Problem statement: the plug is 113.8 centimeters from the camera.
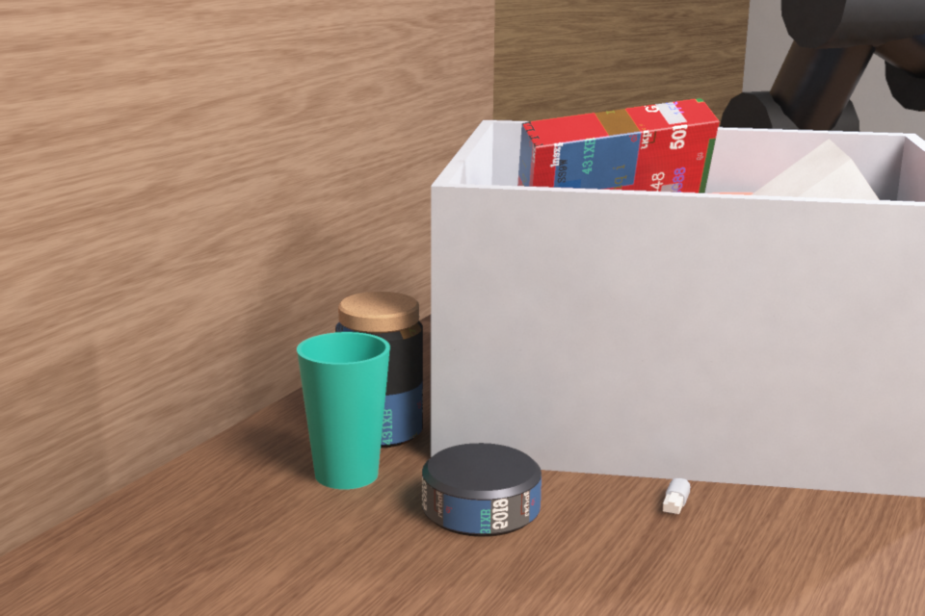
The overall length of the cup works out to 16 centimeters.
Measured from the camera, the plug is 113.8 centimeters away.
